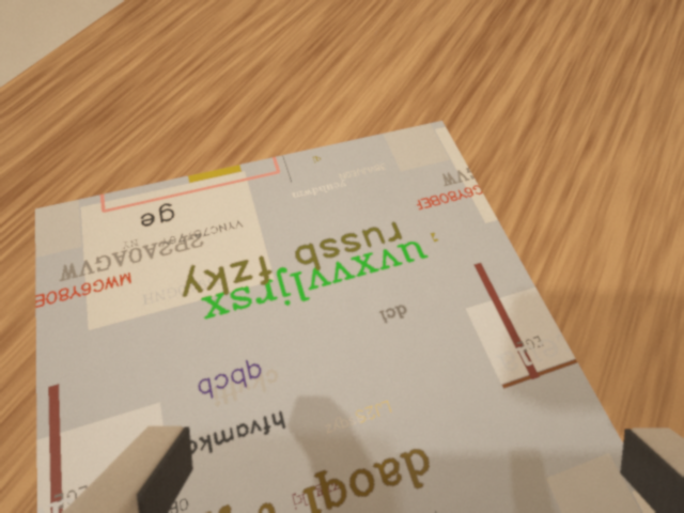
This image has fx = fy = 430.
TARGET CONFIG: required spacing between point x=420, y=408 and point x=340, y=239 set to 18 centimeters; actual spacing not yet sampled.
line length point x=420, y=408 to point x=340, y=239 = 8 centimeters
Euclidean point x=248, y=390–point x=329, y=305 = 5 centimeters
